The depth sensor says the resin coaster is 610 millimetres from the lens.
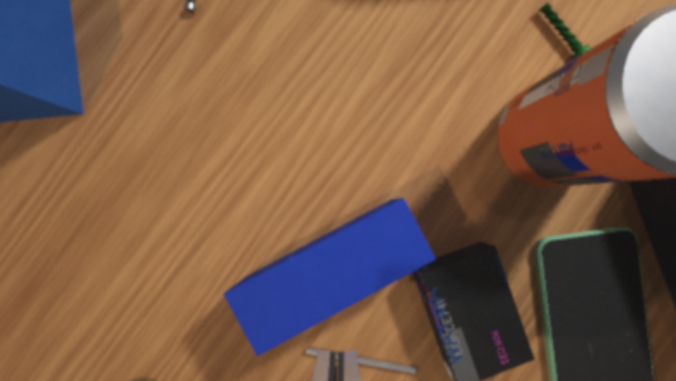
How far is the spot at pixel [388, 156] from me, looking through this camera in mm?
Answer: The camera is 251 millimetres from the spot at pixel [388, 156].
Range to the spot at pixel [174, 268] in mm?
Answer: About 247 millimetres.
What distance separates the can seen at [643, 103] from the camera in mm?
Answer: The can seen at [643, 103] sits about 141 millimetres away.
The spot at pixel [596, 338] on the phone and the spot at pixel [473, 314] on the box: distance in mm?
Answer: It's about 101 millimetres.
